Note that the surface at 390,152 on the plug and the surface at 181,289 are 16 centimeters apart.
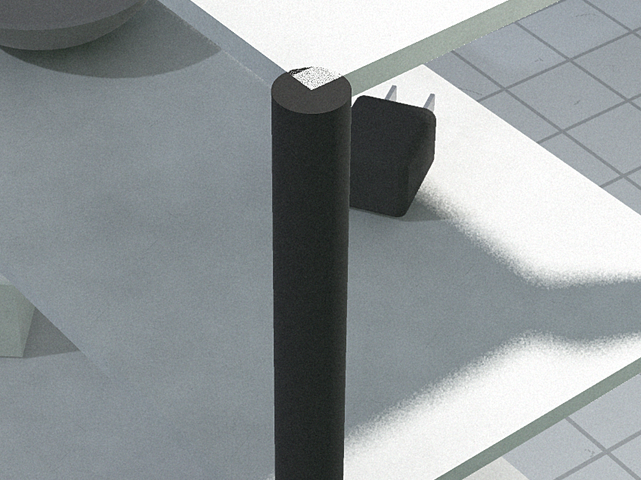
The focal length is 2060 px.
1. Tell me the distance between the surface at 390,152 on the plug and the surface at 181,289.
It comes to 16 centimeters.
